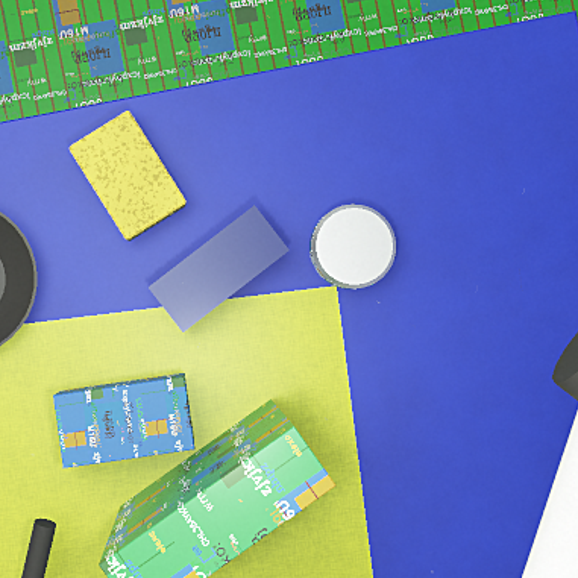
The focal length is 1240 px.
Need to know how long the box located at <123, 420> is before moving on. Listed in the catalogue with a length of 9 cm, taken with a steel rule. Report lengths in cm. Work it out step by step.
Real span ≈ 9.0 cm (from the question)
Answer: 9.0 cm
